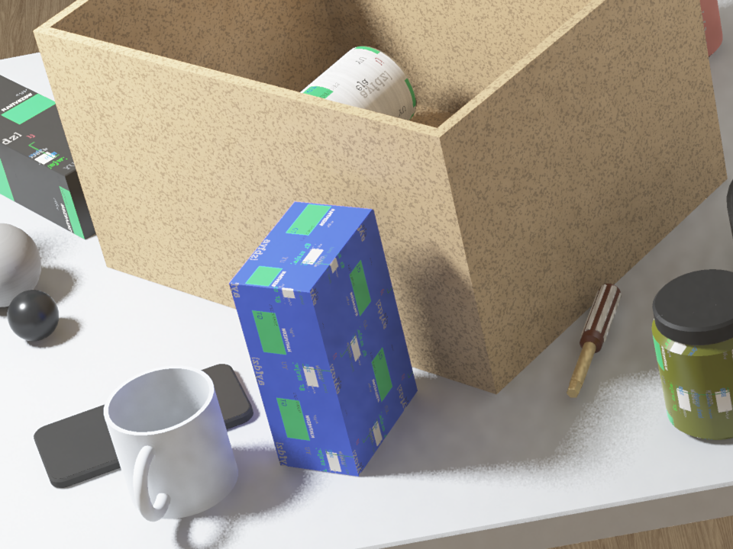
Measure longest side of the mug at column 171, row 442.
0.11 meters.
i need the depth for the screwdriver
2.03 meters.
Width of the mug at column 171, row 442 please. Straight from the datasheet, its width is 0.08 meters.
0.08 meters.
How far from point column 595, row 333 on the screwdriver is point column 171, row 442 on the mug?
0.33 meters.
